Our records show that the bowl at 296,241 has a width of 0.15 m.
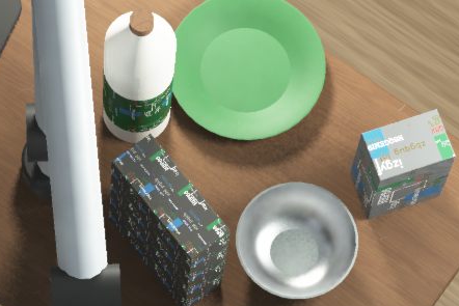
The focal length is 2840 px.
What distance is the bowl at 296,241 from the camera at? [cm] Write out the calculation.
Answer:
Physical size ≈ 15.0 cm (given)
Edge pixels: (236, 241), (357, 241)
Size in the image = 357 - 236 = 121 px
Distance from the camera = focal length × physical size / size in the image = 2840 × 15.0 / 121 = 352.1 cm
